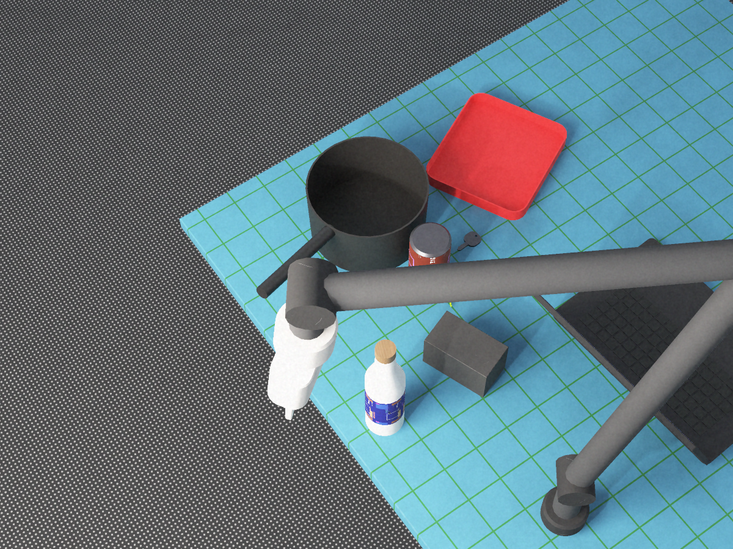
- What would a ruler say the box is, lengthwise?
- 0.12 metres
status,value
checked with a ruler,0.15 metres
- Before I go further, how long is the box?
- 0.15 metres
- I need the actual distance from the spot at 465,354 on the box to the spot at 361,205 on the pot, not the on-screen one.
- 0.44 metres
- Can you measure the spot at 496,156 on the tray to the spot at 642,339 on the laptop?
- 0.51 metres
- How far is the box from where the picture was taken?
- 2.34 metres
